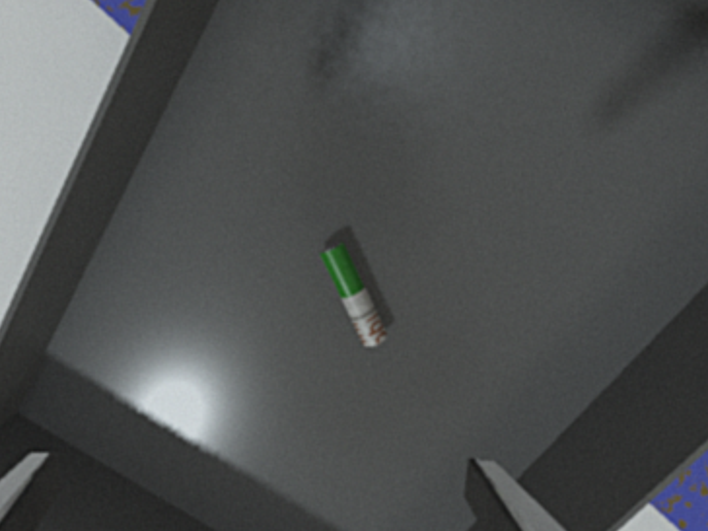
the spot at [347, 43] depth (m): 0.21
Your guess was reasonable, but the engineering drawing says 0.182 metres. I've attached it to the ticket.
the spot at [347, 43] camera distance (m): 0.182
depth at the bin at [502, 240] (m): 0.199
